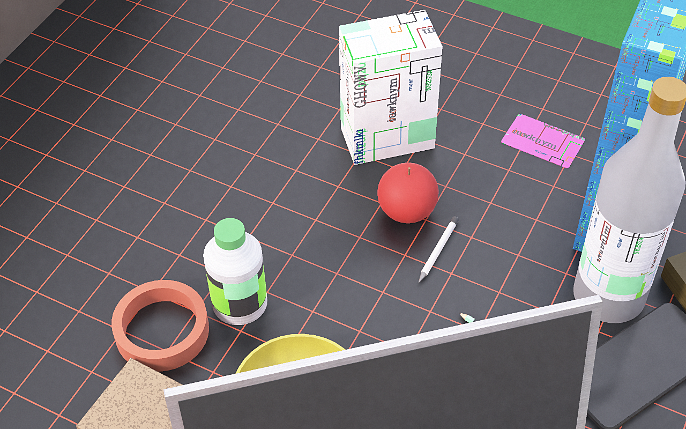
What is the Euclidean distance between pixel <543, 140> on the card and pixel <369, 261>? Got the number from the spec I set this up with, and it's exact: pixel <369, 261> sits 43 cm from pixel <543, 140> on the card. It comes to 43 cm.
